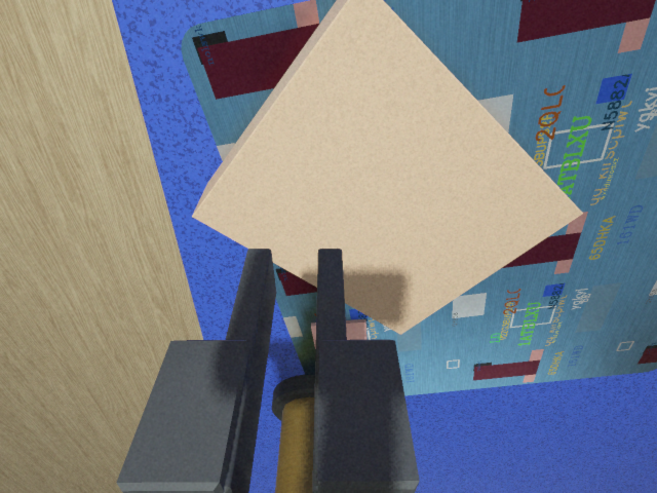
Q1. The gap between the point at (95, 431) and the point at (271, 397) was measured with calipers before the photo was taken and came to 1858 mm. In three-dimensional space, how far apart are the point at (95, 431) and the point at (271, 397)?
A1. 1858 mm.

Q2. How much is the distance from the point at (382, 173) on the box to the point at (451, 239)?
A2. 70 mm.

